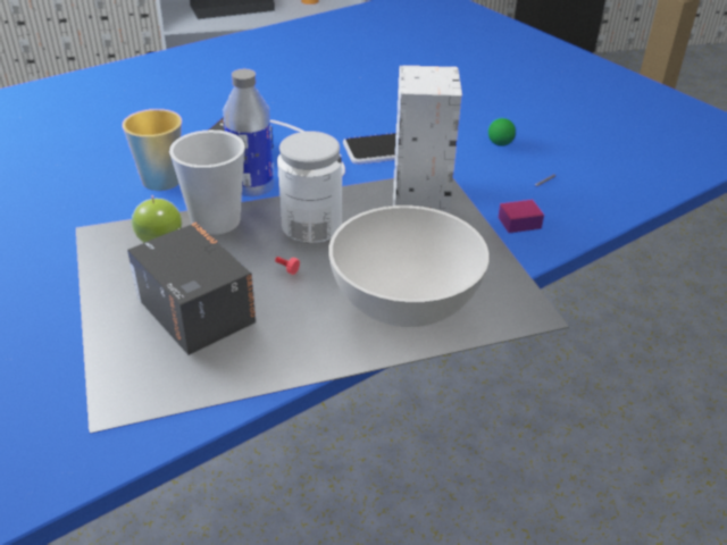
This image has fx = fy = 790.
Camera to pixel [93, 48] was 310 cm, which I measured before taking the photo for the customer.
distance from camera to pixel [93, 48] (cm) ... 310
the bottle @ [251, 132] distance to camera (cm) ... 98.1
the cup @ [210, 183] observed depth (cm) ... 91.1
